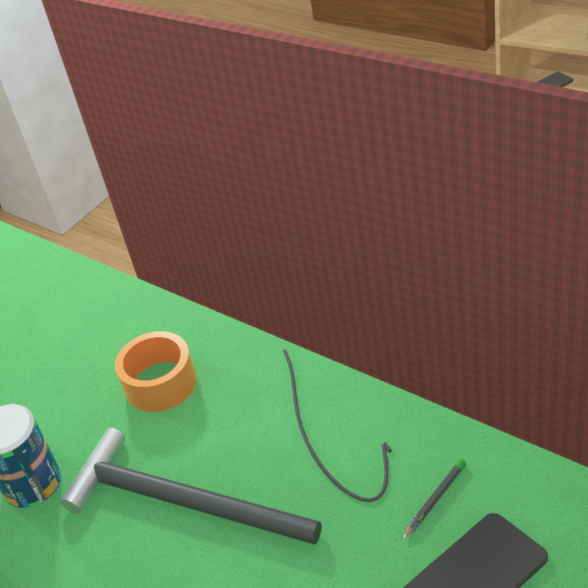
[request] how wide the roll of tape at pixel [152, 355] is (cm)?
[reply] 9.3 cm
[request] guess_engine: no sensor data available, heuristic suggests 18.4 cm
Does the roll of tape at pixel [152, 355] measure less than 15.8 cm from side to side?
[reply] Yes
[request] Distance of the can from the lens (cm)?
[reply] 110.1 cm
